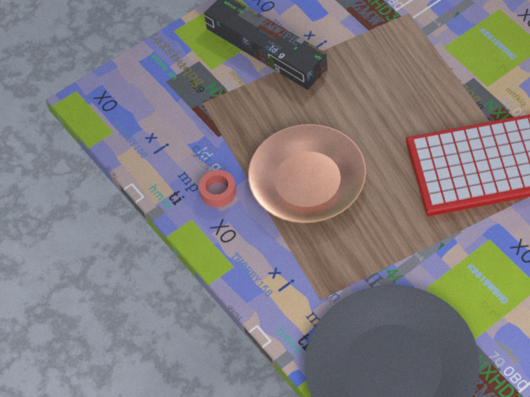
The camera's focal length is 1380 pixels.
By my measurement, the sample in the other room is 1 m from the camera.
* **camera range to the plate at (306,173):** 2 m
